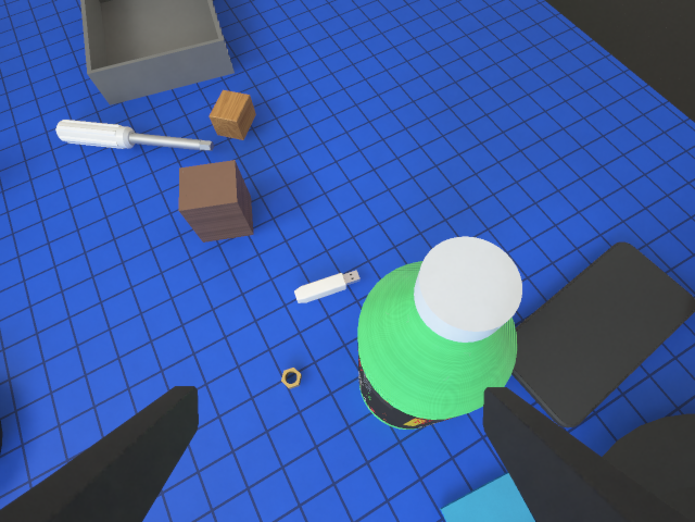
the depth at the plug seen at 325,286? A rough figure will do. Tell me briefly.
I'd say 12 in.
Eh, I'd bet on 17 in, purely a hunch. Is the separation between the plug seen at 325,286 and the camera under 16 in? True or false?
true
